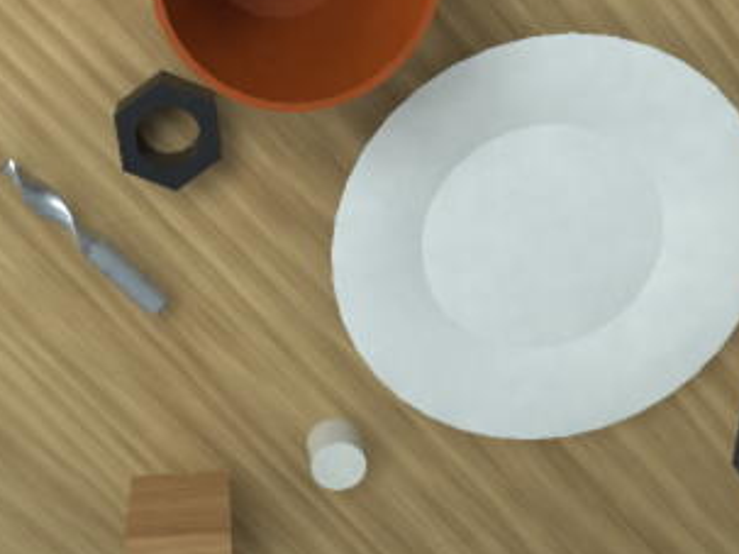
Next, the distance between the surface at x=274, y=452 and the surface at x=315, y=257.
9.6 cm
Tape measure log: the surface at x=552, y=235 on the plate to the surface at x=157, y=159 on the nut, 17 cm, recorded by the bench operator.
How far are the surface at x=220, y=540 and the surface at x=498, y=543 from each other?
14.5 cm
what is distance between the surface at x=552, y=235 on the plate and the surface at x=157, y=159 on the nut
17 cm
